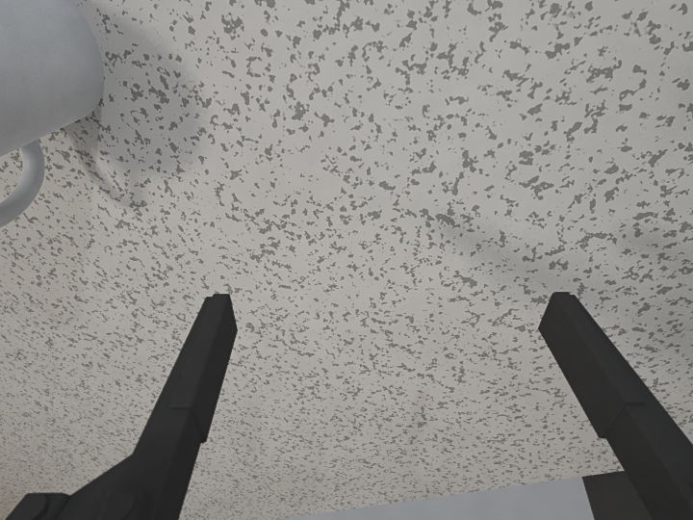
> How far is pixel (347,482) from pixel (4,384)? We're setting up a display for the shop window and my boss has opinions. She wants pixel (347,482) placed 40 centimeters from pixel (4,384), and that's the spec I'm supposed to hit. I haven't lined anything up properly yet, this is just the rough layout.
They're about 40.8 centimeters apart.
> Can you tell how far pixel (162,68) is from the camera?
The camera is 20.3 centimeters from pixel (162,68).
